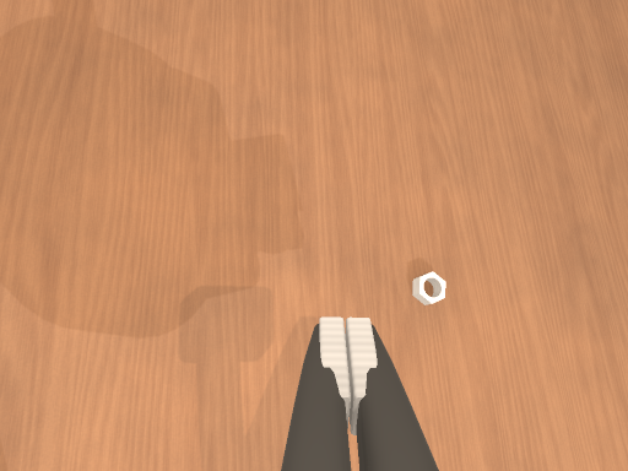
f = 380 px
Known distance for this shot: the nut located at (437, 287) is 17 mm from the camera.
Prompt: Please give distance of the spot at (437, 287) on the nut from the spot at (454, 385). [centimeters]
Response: ~4.3 cm

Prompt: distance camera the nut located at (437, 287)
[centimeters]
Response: About 17.4 cm, going by the photo. Is 17 mm a typo?

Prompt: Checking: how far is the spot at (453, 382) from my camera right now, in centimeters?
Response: ~16.7 cm

